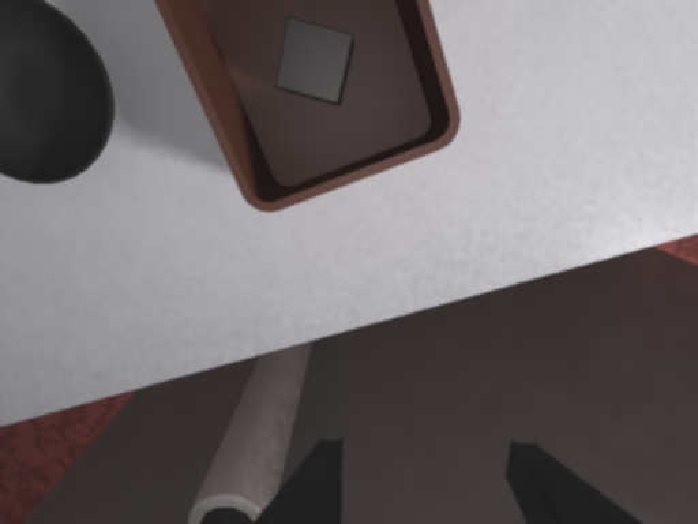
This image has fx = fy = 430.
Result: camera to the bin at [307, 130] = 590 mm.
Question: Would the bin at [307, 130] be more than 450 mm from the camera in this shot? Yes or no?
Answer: Yes

